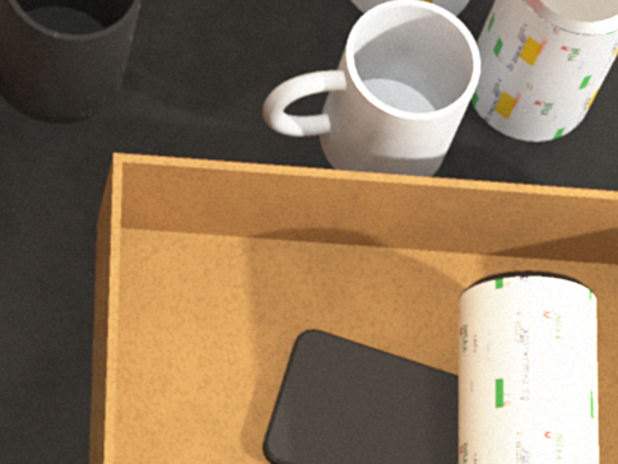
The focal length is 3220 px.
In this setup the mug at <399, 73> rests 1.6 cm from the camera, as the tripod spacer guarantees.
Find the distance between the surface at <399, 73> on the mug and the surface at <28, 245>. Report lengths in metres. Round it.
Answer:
I get 0.2 metres.
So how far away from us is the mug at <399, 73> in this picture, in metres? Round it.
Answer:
That 1.6 cm doesn't fit this picture. I'd estimate 1.6 metres.
